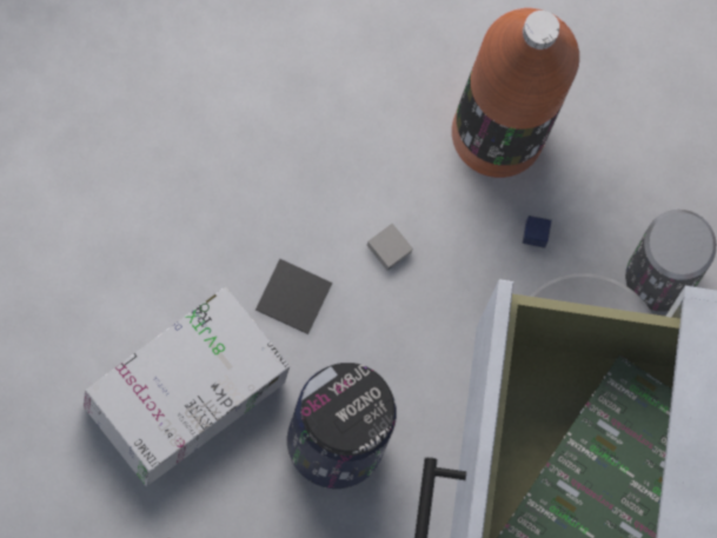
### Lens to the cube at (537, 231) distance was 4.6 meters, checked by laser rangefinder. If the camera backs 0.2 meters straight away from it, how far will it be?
4.8 meters.

